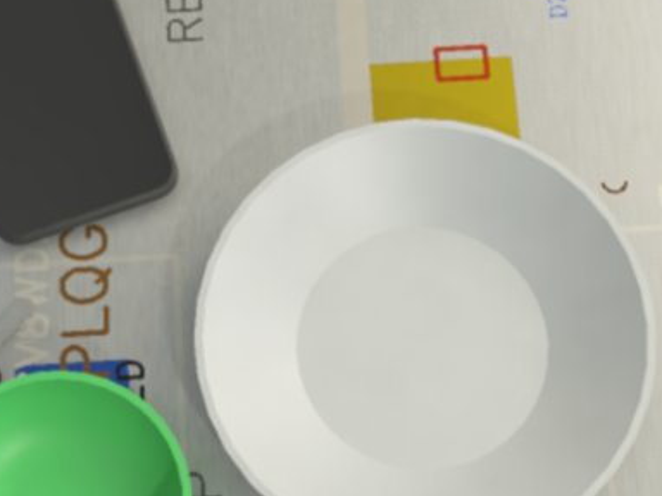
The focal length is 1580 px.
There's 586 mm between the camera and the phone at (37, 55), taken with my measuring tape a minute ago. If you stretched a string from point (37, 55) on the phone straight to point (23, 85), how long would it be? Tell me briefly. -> The direct distance between point (37, 55) on the phone and point (23, 85) works out to 13 mm.
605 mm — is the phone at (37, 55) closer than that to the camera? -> yes
